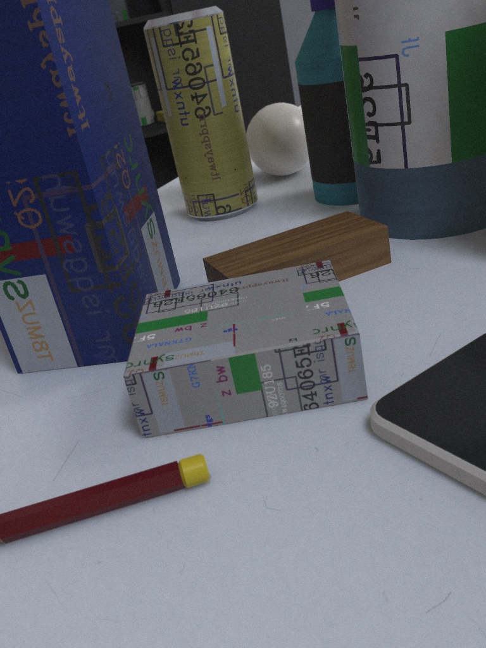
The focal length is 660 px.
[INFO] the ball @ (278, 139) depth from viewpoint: 506mm
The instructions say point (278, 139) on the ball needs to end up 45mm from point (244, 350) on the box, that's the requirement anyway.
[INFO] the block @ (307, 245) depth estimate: 328mm
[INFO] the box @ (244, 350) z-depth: 226mm
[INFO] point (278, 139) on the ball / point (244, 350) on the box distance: 319mm
